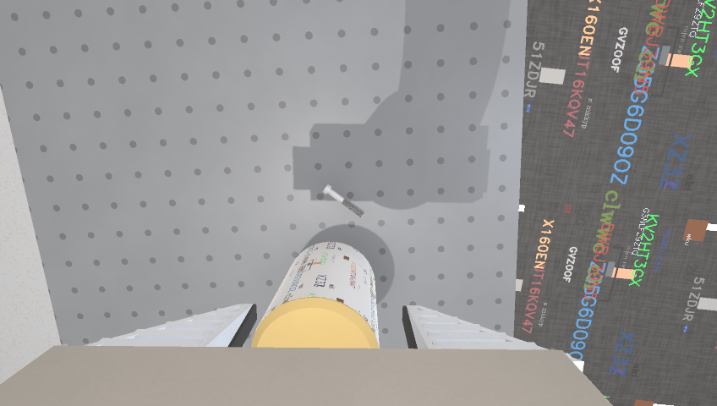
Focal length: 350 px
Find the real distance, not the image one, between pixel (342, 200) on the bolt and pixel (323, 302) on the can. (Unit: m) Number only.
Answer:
0.108
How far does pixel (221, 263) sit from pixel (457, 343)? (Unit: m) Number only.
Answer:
0.256
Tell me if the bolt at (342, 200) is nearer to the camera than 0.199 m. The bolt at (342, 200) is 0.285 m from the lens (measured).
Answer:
no
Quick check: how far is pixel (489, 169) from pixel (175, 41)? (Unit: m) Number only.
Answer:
0.265
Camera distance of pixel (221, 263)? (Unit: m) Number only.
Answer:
0.304
